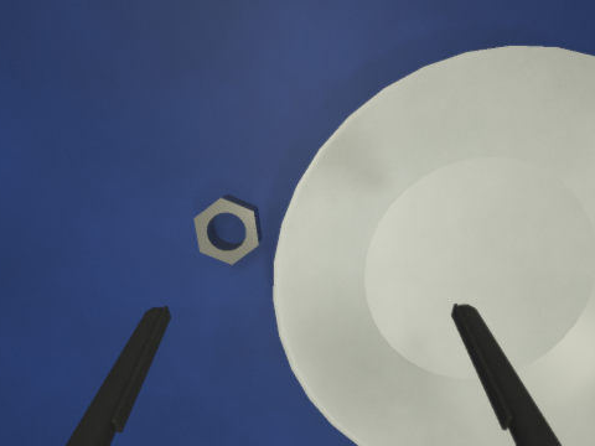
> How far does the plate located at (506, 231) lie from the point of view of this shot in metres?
~0.167 m
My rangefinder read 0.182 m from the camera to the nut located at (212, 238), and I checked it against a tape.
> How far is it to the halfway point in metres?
0.091 m
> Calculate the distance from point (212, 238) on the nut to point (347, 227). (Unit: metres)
~0.065 m
